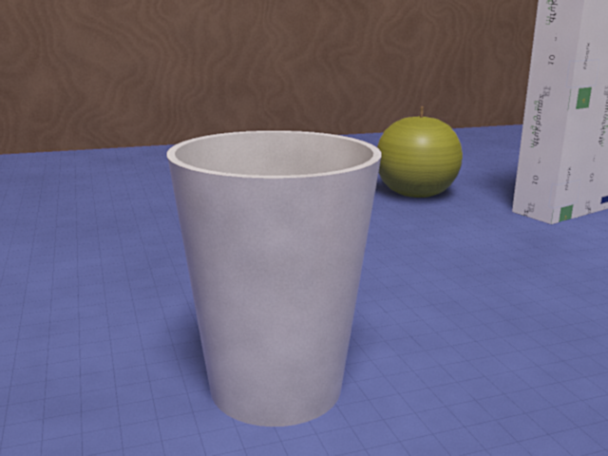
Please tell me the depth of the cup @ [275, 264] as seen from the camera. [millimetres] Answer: Around 239 millimetres.
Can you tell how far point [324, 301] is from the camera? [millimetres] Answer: Around 254 millimetres.
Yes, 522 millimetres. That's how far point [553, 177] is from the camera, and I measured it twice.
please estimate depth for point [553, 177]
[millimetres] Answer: 522 millimetres.
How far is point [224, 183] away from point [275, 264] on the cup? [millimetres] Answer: Around 36 millimetres.
